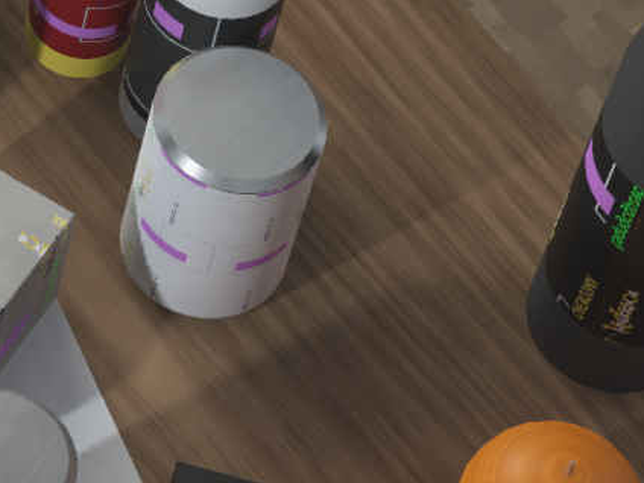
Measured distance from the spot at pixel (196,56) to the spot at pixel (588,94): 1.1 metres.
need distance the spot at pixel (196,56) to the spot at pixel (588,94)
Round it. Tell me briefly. It comes to 1.1 metres.
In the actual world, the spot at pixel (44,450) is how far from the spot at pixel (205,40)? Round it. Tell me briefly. I get 0.2 metres.
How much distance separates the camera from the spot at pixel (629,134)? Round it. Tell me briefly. That's 1.6 metres.
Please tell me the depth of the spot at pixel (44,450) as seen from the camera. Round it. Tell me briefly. The camera is 1.5 metres from the spot at pixel (44,450).
